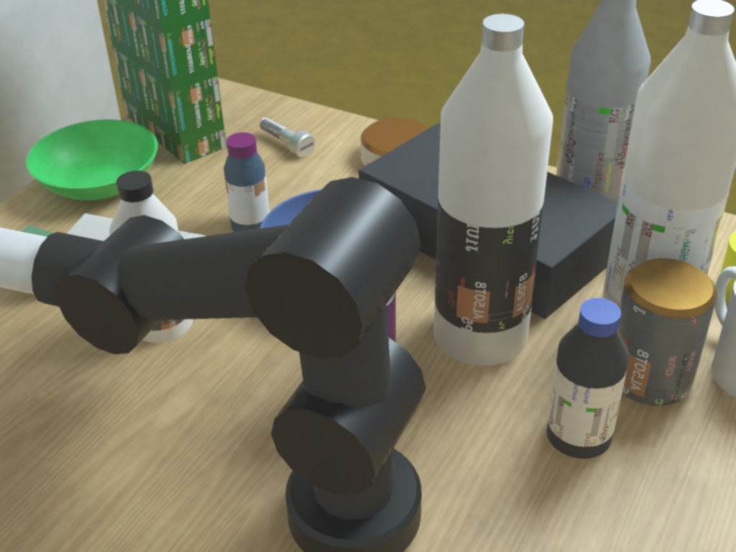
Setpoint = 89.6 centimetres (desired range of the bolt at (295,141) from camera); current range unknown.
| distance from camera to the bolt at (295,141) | 115.2 centimetres |
